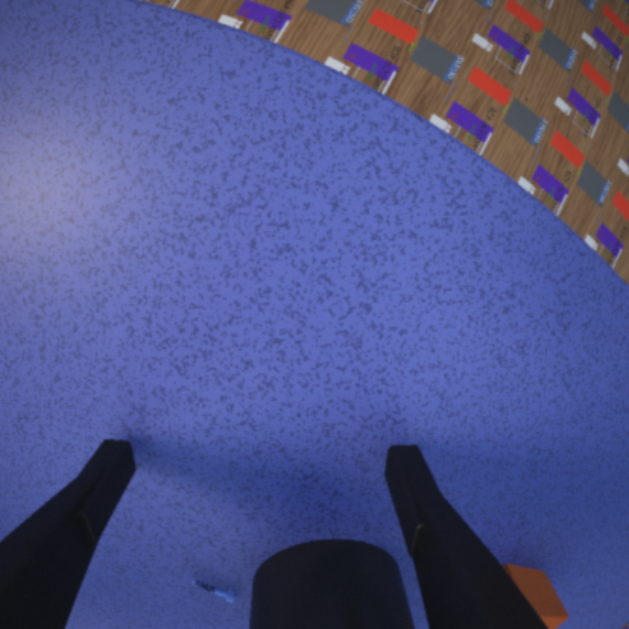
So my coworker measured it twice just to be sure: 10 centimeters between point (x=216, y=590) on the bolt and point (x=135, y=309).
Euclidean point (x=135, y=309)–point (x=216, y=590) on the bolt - 10 centimeters
